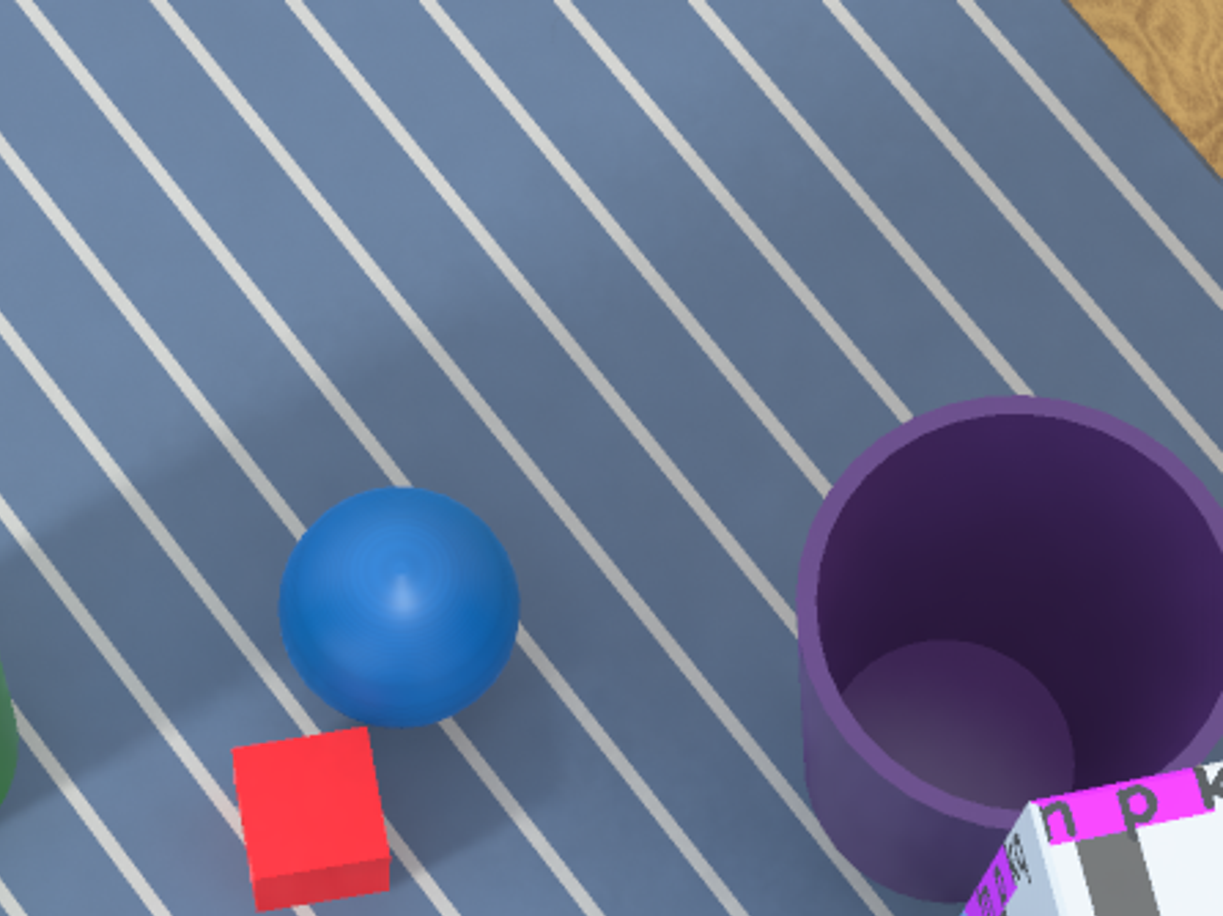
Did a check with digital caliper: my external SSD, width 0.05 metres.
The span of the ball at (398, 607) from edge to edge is 0.04 metres.
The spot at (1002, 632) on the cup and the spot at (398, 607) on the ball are 0.1 metres apart.
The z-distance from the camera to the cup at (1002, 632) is 0.68 metres.
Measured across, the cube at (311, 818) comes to 0.02 metres.
